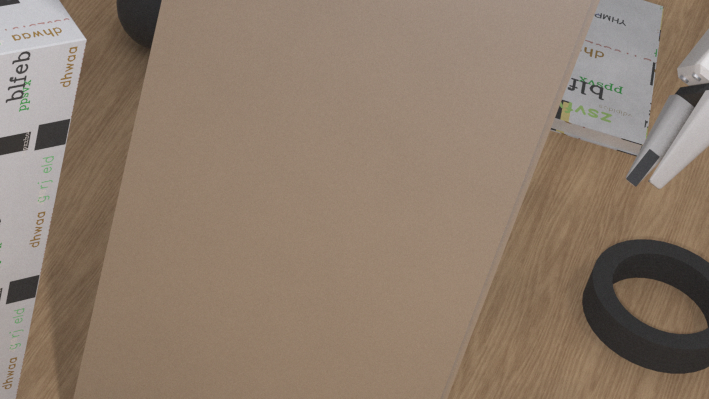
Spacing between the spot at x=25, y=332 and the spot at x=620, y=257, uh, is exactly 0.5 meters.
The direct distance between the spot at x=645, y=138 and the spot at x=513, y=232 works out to 0.2 meters.
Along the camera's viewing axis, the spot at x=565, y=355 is 1.7 meters out.
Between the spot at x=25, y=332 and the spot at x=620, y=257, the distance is 0.5 meters.
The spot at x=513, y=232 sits 1.8 meters from the camera.
